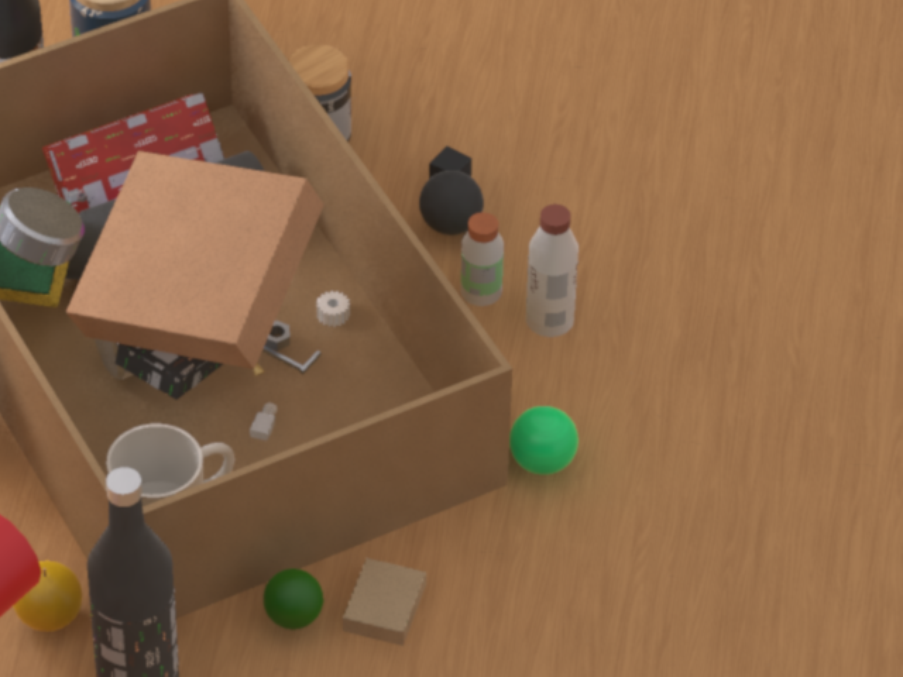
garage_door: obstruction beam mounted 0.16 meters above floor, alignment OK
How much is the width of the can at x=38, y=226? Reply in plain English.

Edge to edge, the can at x=38, y=226 spans 0.08 meters.

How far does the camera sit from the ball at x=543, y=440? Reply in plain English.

Along the camera's viewing axis, the ball at x=543, y=440 is 3.55 meters out.

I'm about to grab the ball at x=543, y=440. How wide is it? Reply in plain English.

In reality, the ball at x=543, y=440 is 0.06 meters wide.

